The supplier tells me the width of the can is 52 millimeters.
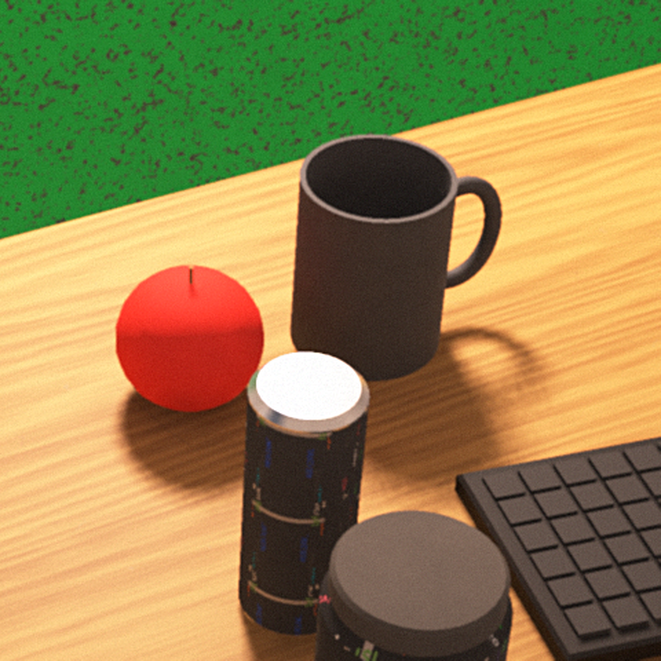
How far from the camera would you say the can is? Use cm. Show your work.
True size ≈ 5.2 cm (as stated)
Endpoints: (242, 491), (359, 497)
Size in the image = √((359 - 242)² + (497 - 491)²) = 117 px
Focal length ≈ 2090 px
Distance = focal length × true size / size in the image = 2090 × 5.2 / 117 = 92.9 cm
